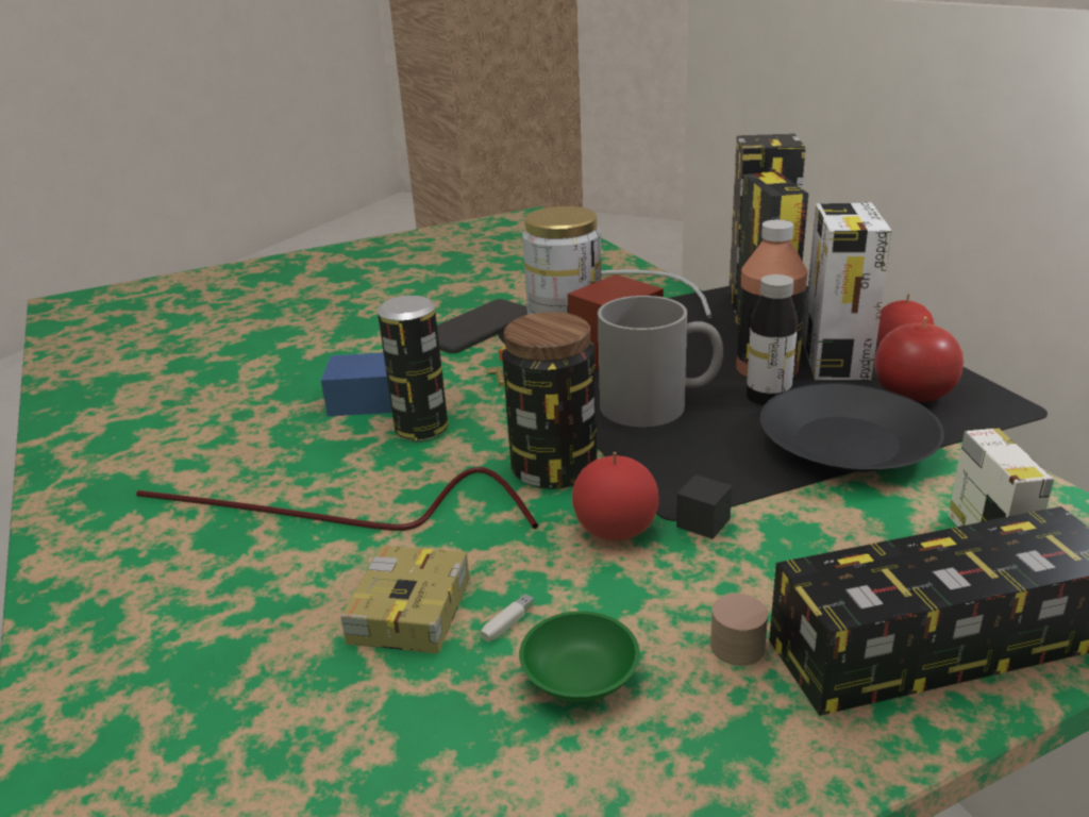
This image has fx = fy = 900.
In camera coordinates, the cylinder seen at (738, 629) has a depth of 0.58 m.
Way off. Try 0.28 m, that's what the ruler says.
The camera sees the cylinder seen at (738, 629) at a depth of 0.28 m.
